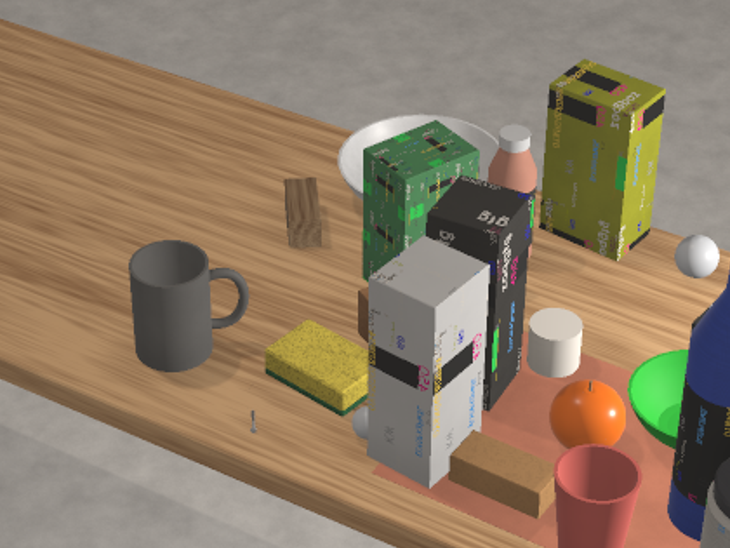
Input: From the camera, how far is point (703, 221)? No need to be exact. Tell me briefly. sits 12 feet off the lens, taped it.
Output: Point (703, 221) is at a depth of 12 feet.
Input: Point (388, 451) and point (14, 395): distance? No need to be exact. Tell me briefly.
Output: In the real scene, point (388, 451) and point (14, 395) are separated by 5 feet, point to point.
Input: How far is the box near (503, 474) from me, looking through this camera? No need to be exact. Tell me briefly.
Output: Seen from the camera, the box near (503, 474) lies at a depth of 6 feet.
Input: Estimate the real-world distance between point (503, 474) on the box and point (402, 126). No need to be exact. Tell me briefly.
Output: From point (503, 474) on the box to point (402, 126) it is 2 feet.
